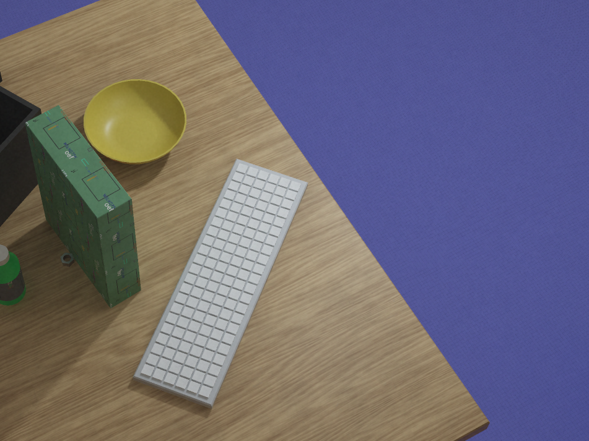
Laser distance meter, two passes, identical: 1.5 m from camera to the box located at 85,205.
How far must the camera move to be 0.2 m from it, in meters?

1.3 m

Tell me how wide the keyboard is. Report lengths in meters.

about 0.1 m

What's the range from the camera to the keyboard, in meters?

about 1.7 m

